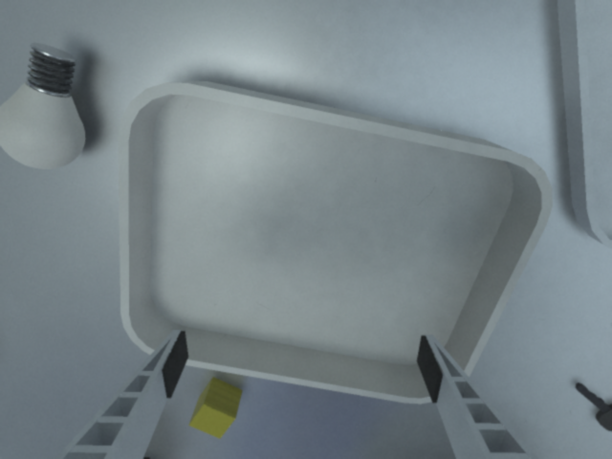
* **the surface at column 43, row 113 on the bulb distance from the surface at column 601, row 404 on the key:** 37 cm
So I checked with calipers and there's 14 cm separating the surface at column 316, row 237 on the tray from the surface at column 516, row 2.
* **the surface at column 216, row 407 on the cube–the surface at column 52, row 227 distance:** 14.6 cm
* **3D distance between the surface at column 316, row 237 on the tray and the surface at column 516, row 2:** 14 cm
